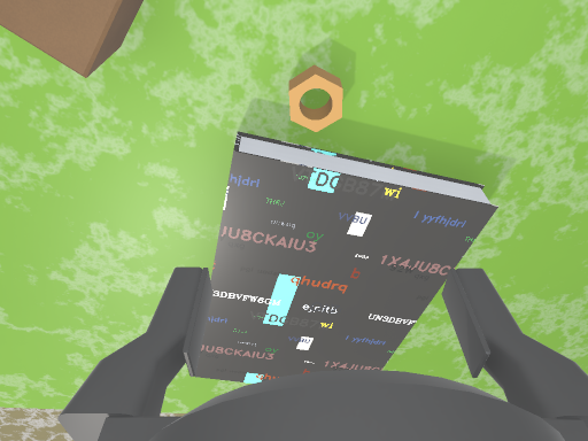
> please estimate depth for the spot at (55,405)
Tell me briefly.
16.1 in.
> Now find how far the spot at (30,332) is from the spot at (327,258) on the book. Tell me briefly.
Looks like 10.2 in.
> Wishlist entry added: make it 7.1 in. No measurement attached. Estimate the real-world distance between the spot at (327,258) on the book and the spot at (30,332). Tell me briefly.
Close to 10.2 in.
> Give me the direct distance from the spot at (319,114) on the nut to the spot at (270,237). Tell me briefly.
Close to 3 in.
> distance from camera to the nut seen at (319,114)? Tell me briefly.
The camera is 8.1 in from the nut seen at (319,114).
